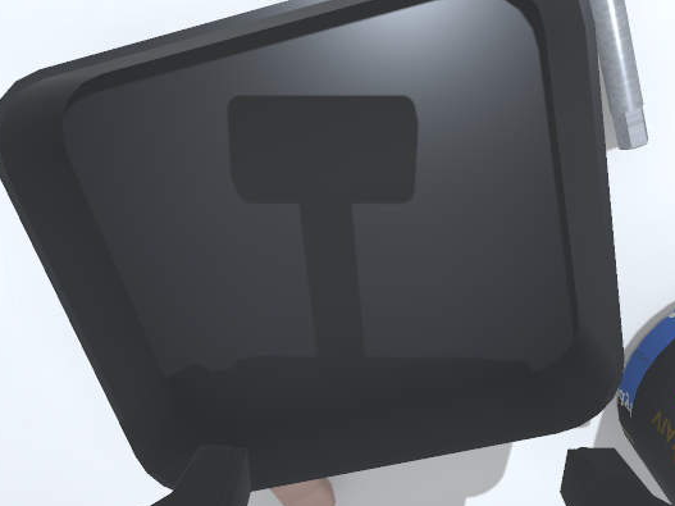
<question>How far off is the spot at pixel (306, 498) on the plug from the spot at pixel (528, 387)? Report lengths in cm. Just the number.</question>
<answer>8.5</answer>
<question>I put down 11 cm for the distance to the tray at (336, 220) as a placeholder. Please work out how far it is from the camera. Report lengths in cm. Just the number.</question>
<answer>15.7</answer>
